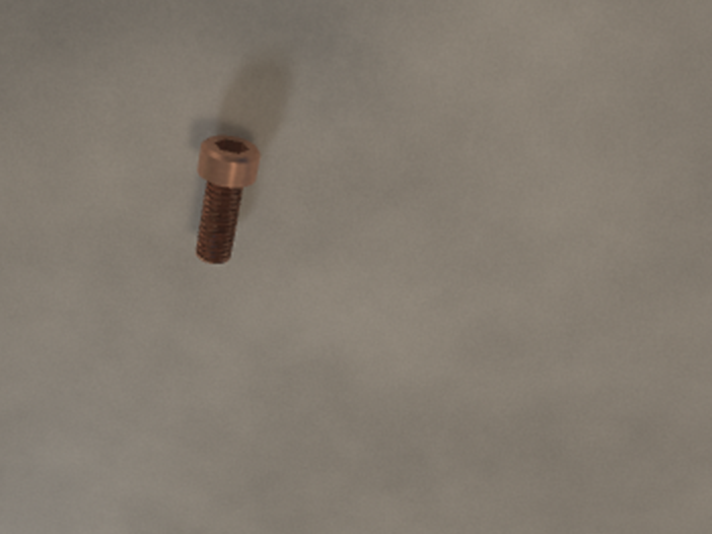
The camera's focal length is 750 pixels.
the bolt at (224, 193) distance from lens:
188 millimeters.
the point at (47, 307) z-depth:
219 millimeters.
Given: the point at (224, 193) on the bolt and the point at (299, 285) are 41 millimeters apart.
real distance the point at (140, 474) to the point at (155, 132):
122 millimeters.
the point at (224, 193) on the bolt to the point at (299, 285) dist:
41 millimeters.
